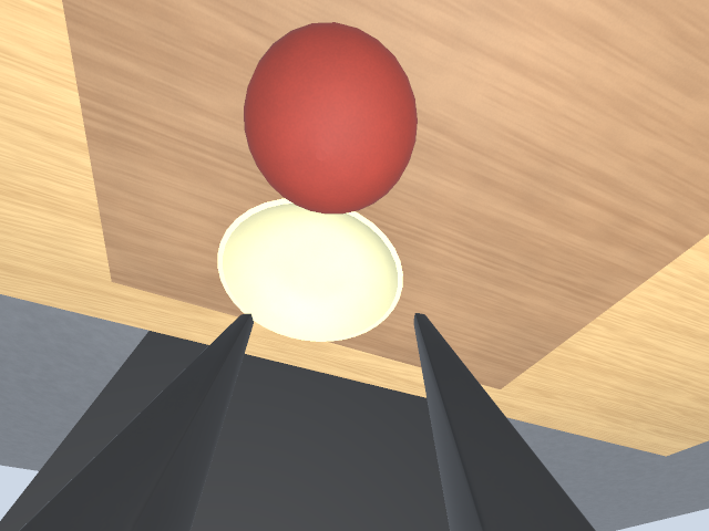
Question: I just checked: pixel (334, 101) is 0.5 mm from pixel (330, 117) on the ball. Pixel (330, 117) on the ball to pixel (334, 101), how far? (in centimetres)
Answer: That 0.5 mm doesn't fit this picture. I'd estimate 0.5 centimetres.

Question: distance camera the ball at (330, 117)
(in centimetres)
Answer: 8.5 centimetres

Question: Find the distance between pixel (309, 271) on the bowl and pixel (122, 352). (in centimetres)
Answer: 204.8 centimetres

